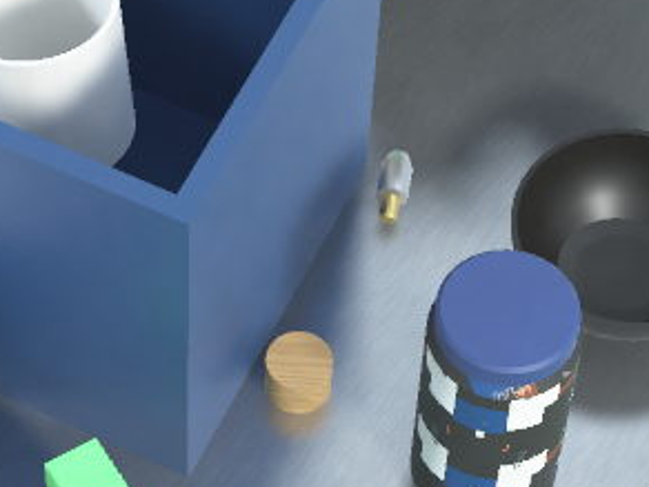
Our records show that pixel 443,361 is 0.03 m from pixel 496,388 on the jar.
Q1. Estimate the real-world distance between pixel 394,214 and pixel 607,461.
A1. Approximately 0.19 m.

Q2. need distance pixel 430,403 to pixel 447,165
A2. Approximately 0.24 m.

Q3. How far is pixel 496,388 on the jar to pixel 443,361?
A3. 0.03 m.

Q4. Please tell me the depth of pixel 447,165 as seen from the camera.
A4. Approximately 1.81 m.

